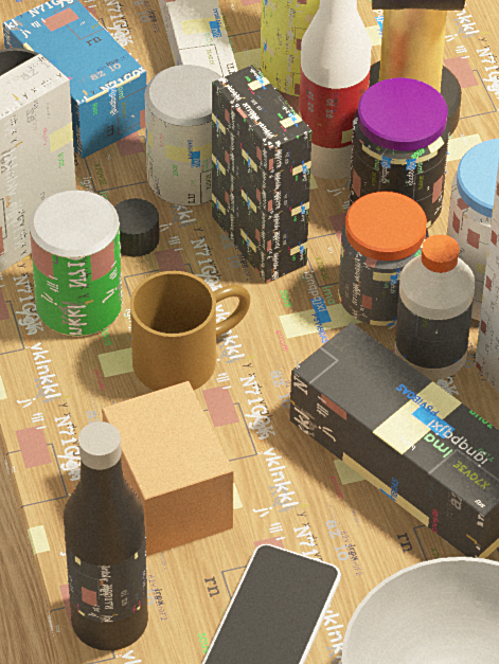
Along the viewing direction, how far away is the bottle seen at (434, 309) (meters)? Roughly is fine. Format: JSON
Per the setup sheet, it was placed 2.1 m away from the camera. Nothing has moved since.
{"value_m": 2.1}
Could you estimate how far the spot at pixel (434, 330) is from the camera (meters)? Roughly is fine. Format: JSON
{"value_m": 2.1}
